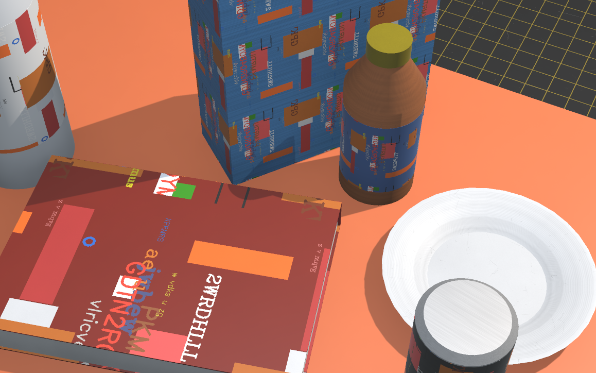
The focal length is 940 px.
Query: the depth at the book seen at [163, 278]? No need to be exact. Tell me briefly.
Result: 25 inches from the camera.
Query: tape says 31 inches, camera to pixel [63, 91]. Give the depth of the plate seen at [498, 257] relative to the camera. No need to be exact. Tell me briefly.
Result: 26 inches.
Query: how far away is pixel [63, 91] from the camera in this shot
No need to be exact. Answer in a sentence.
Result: The camera is 31 inches from pixel [63, 91].
